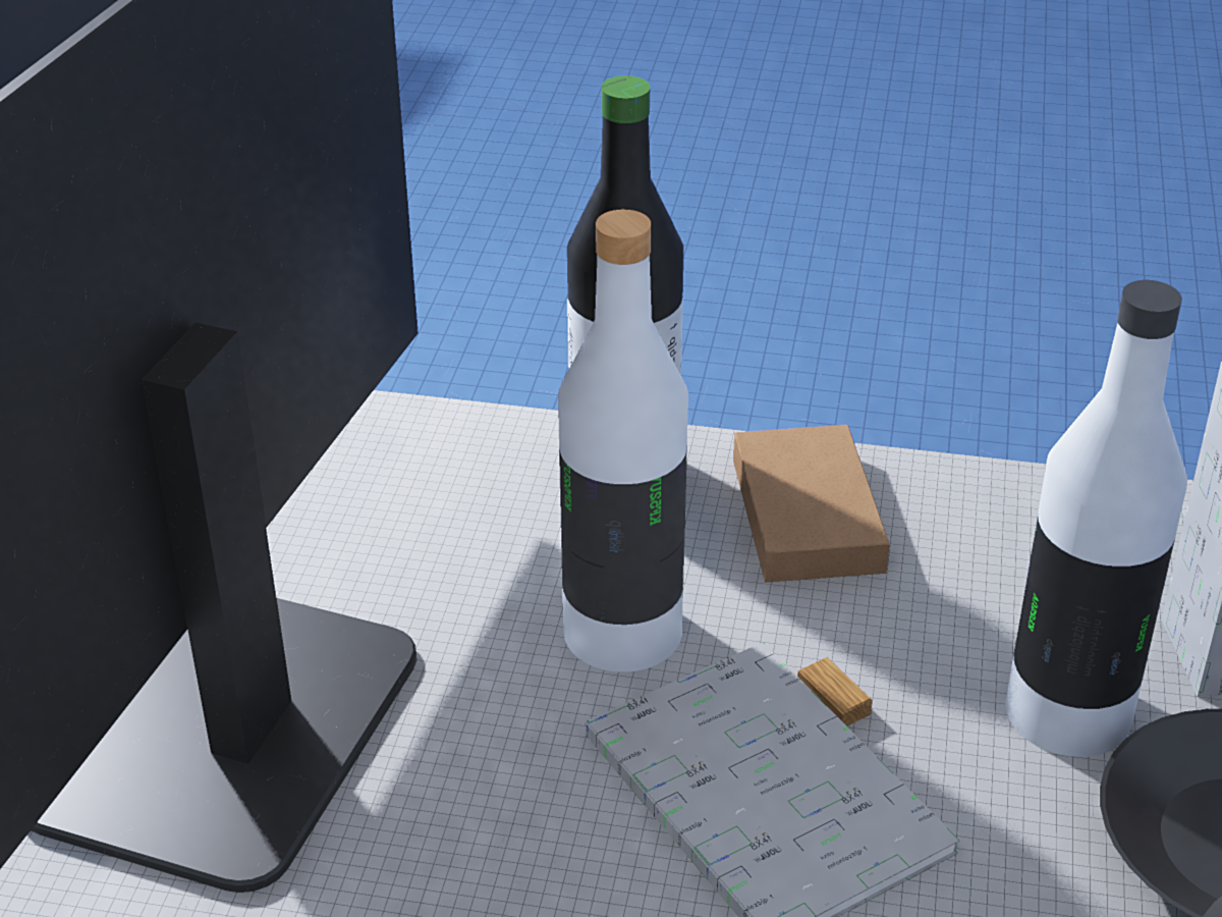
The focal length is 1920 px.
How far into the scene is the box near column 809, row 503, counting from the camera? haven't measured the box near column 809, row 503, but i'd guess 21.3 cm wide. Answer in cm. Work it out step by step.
Real span ≈ 8.8 cm
Endpoints: (749, 518), (869, 487)
Span in pixels = √((869 − 749)² + (518 − 487)²) = 124 px
Depth = focal length × real span ÷ span in pixels = 1920 × 8.8 ÷ 124 = 136.3 cm
